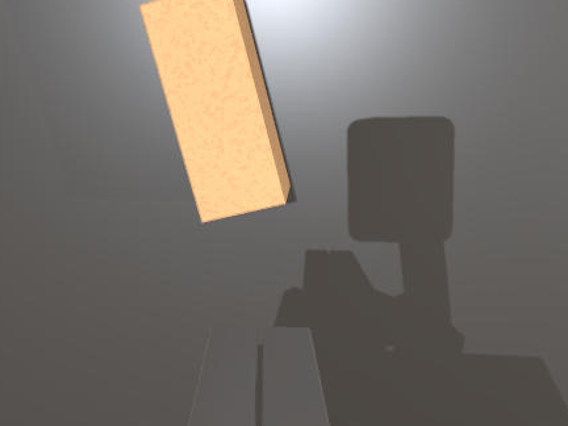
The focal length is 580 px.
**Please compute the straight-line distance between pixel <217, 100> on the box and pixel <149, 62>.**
Around 1.8 inches, point to point.

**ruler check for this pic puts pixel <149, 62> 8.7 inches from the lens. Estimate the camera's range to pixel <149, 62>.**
8.7 inches.

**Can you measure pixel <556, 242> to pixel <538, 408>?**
It comes to 2.8 inches.

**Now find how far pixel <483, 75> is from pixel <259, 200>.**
I get 3.7 inches.

